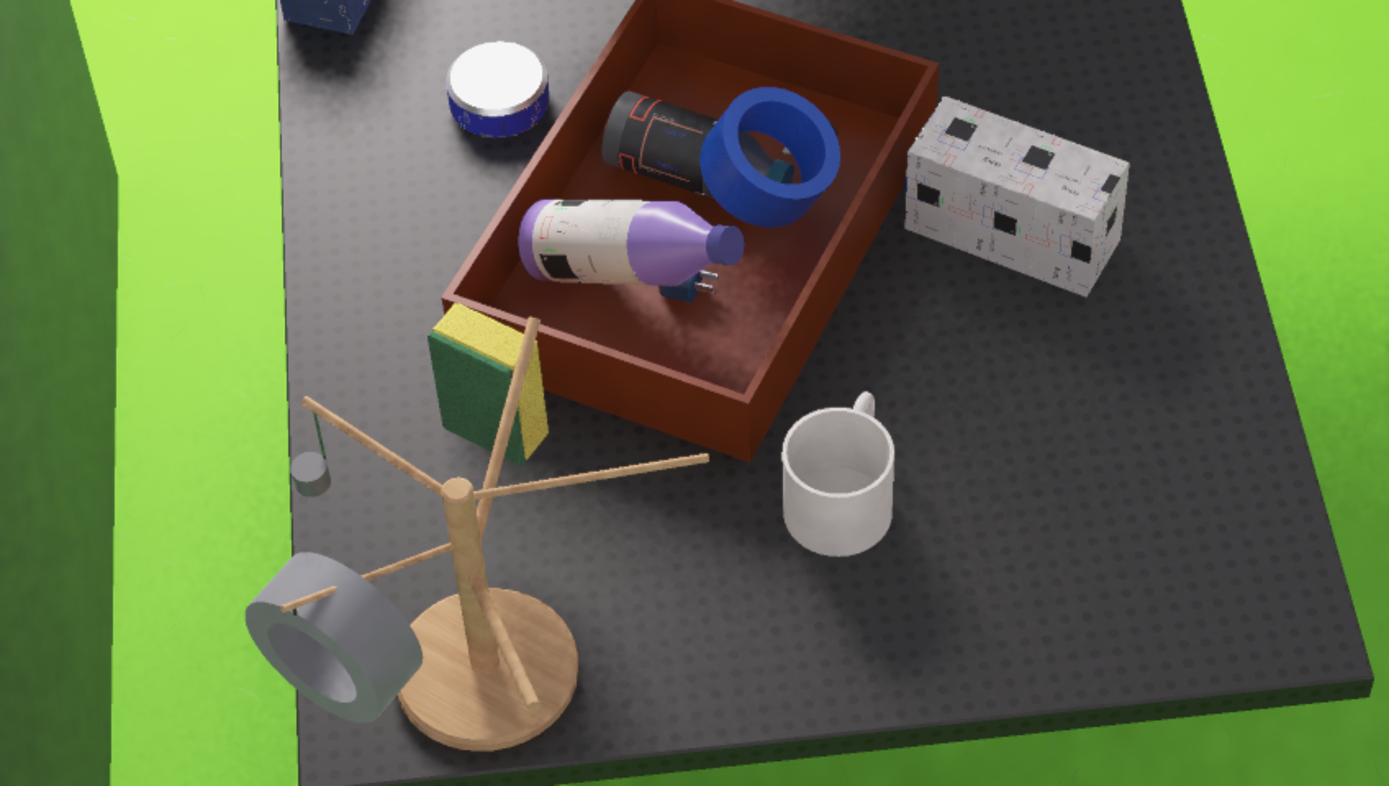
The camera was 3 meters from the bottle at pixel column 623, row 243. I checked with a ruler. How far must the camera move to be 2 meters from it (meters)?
1

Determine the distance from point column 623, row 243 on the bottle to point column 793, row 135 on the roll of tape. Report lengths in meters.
0.26

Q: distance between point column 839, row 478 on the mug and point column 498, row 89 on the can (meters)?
0.6

